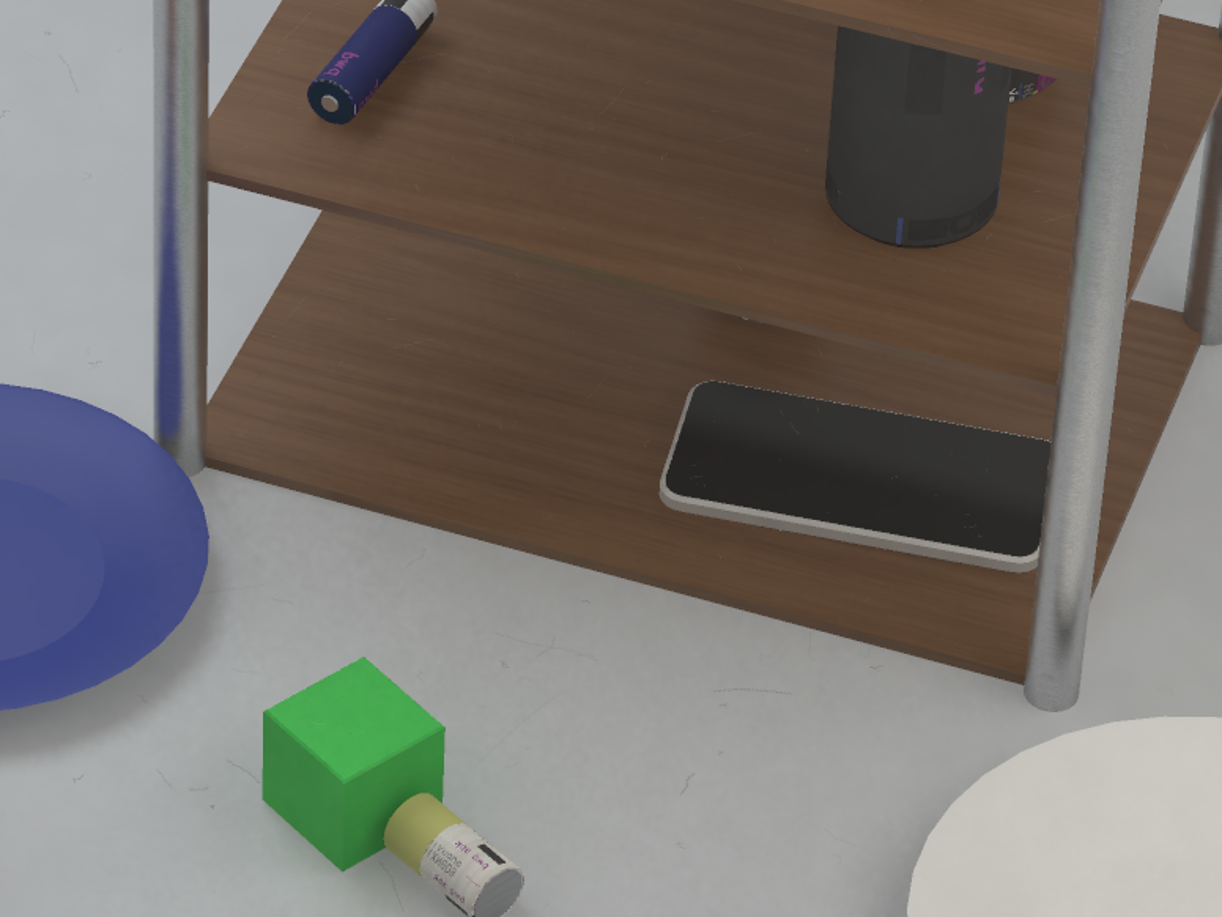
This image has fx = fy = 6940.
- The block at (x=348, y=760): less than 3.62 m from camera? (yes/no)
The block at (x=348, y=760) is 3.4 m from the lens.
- yes
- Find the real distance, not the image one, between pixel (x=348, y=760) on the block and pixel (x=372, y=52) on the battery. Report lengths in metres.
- 0.38 m
